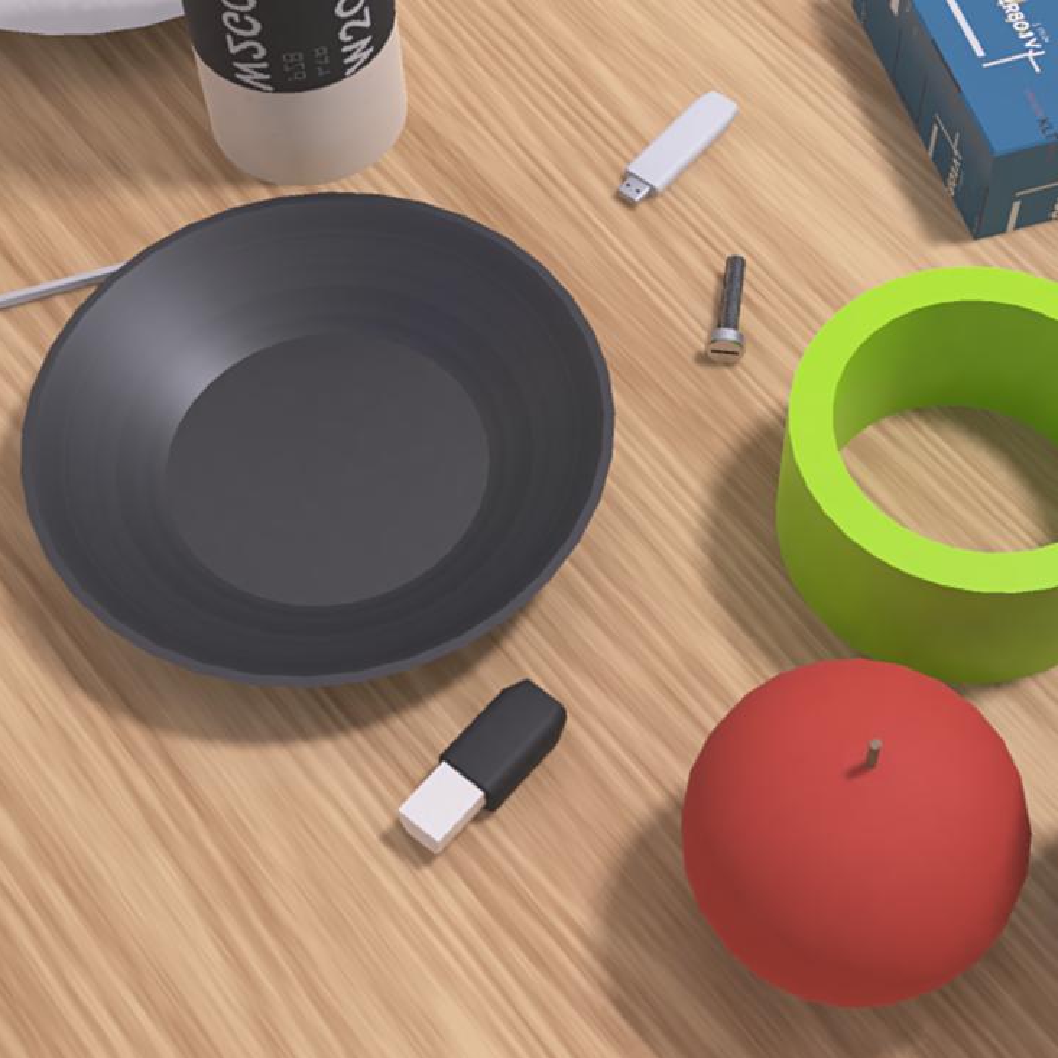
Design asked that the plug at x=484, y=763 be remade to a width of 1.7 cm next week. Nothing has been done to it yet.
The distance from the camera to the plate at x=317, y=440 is 58.2 cm.
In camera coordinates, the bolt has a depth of 59.5 cm.
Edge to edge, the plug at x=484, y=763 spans 1.9 cm.
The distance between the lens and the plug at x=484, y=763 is 52.1 cm.
